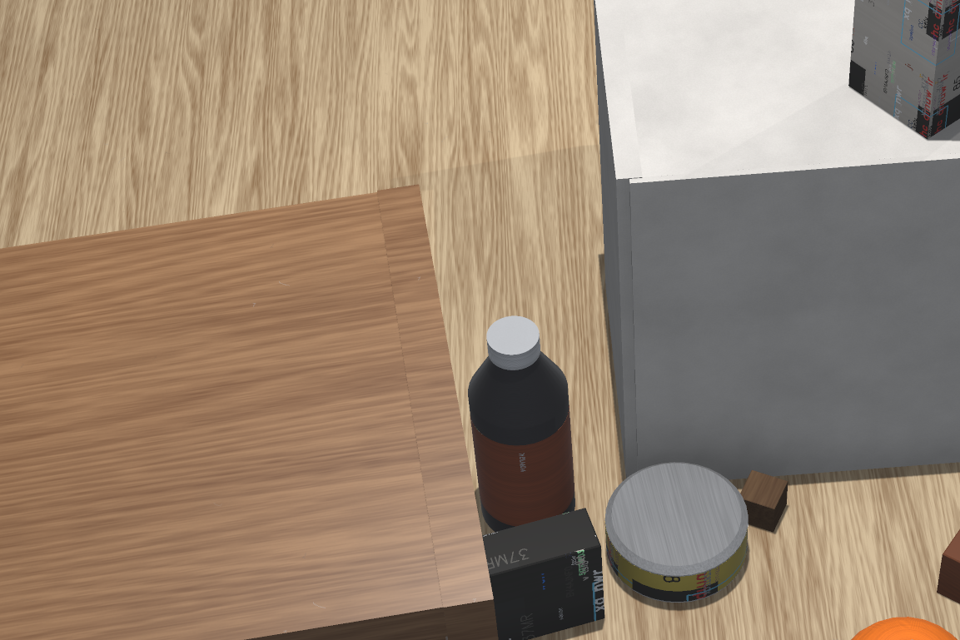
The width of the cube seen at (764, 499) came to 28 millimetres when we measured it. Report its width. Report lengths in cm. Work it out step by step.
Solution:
Physical size = 2.8 cm (your figure)
There's nothing to calculate: the width is 2.8 cm.
